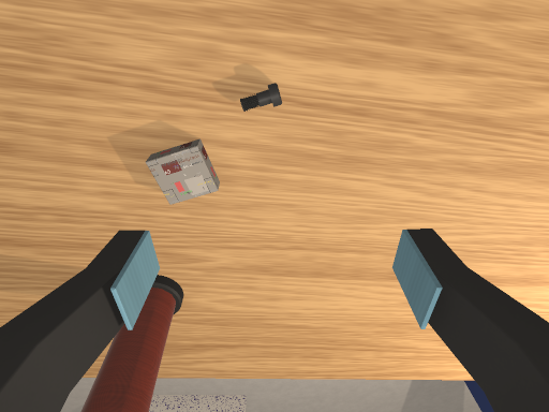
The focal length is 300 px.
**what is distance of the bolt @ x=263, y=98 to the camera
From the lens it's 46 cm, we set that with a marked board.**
46 cm

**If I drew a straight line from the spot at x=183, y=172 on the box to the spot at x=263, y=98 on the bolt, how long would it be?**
18 cm

